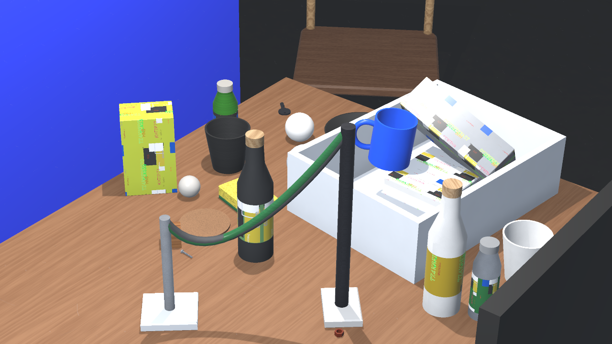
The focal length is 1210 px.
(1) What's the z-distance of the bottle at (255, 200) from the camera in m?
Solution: Approx. 1.96 metres.
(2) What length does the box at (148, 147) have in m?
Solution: Approx. 0.17 metres.
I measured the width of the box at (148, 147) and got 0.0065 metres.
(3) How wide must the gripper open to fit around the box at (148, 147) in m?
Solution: That 0.0065 metres doesn't fit this picture. I'd estimate 0.09 metres.
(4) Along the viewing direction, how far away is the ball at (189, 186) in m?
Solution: Approx. 2.16 metres.
